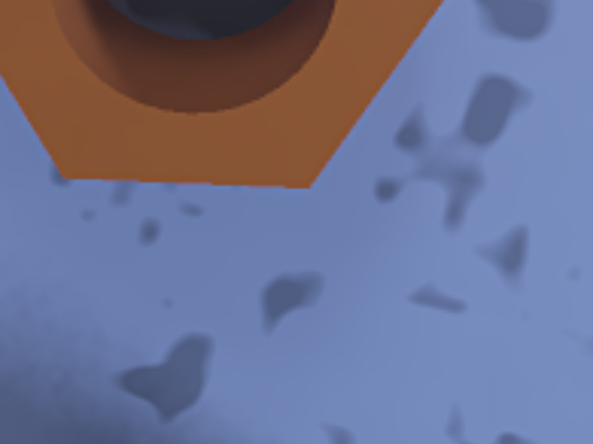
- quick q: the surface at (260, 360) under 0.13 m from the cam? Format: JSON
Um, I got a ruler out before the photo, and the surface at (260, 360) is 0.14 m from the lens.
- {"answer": false}
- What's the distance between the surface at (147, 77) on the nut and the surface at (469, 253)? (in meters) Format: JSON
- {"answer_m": 0.034}
